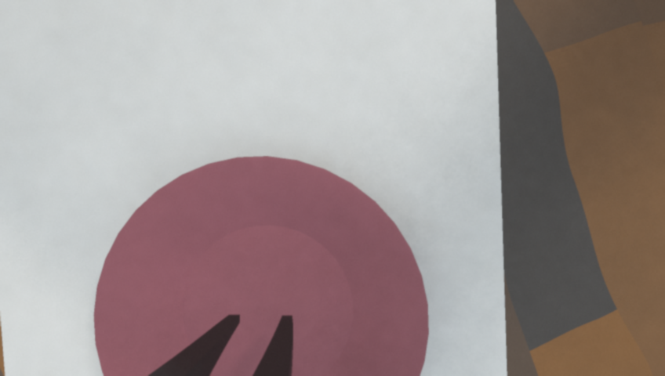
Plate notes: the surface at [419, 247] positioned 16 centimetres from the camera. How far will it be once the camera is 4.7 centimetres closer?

11.3 centimetres

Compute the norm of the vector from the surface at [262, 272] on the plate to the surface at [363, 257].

5.4 centimetres

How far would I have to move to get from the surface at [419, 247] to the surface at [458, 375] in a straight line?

7.3 centimetres

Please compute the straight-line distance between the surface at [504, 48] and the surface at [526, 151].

5.5 centimetres

